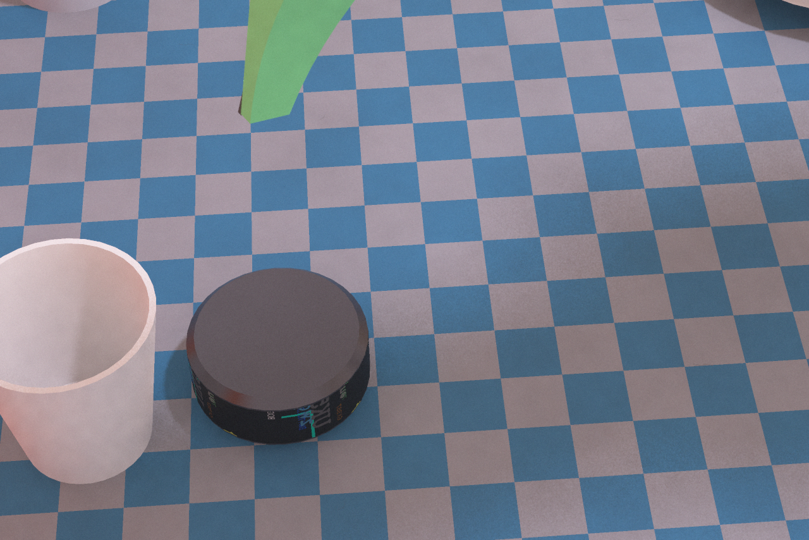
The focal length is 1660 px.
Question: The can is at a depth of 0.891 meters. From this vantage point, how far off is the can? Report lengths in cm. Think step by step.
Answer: Distance from the camera ≈ 89.1 cm (as stated)
So the depth is 89.1 cm.
